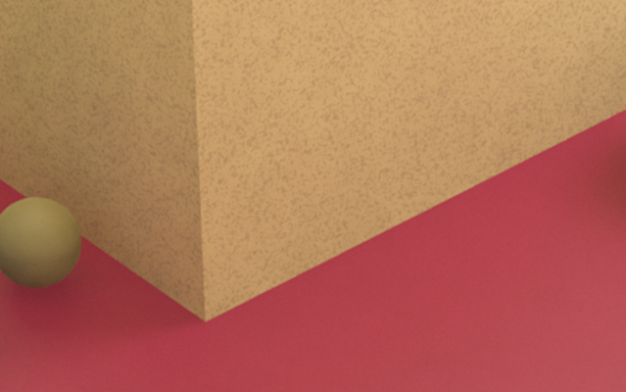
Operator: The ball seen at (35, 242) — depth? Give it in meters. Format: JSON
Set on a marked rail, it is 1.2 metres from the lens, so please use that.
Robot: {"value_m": 1.2}
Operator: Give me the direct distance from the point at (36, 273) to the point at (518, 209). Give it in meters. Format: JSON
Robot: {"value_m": 0.2}
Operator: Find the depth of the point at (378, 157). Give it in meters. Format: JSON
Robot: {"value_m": 1.2}
